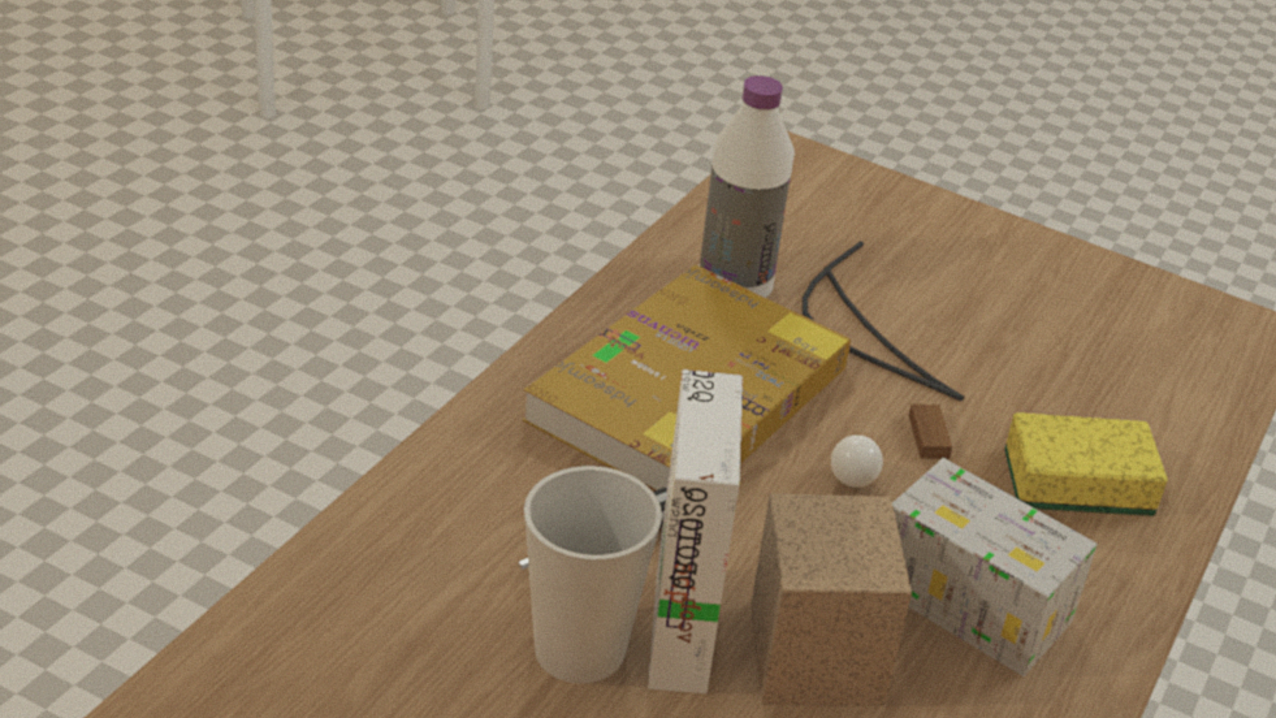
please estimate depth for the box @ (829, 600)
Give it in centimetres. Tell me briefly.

Roughly 101.6 centimeters.

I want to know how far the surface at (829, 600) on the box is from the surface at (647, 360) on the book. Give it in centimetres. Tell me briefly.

Around 31.9 centimeters, point to point.

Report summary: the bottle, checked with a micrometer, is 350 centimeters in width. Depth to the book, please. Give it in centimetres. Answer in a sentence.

I'd say 127.4 centimeters.

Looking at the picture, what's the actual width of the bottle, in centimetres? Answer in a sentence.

I think there's been a mix-up: it looks like 6 centimeters, not 350 centimeters.

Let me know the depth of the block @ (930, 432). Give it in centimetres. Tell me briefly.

Maybe 128.2 centimeters.

